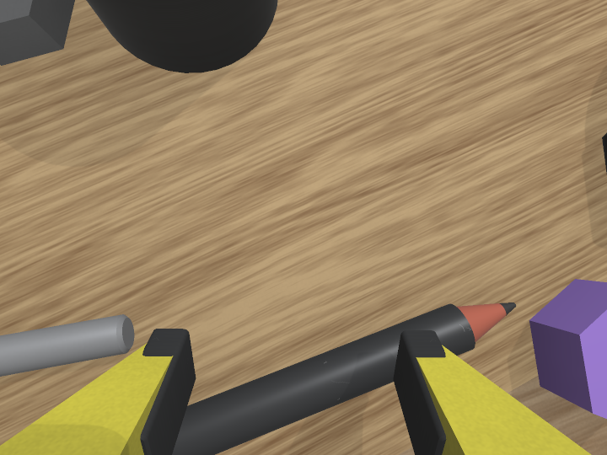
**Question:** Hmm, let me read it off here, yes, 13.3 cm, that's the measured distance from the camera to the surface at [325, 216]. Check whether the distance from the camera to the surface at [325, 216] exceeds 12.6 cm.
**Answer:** yes

